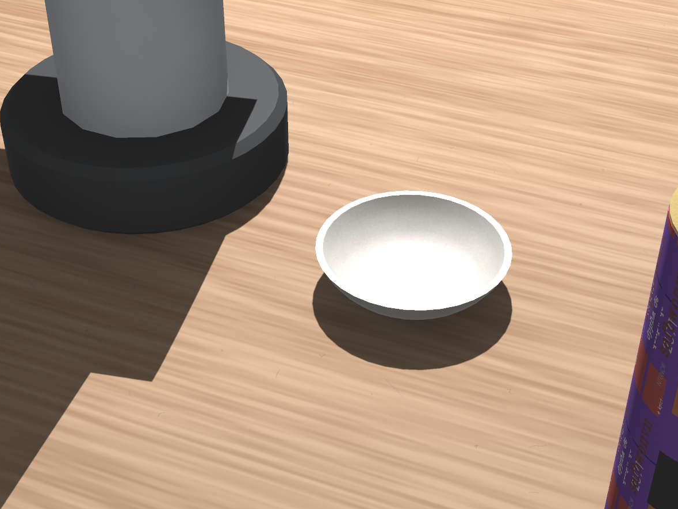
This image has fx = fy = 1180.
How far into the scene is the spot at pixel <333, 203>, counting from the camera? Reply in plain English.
In camera coordinates, the spot at pixel <333, 203> has a depth of 54.1 cm.
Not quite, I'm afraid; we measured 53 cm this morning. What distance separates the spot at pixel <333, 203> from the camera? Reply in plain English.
The spot at pixel <333, 203> has a depth from the camera of 53 cm.
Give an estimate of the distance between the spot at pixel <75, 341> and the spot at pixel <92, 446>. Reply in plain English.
The vector from the spot at pixel <75, 341> to the spot at pixel <92, 446> has a length of 5.7 cm.
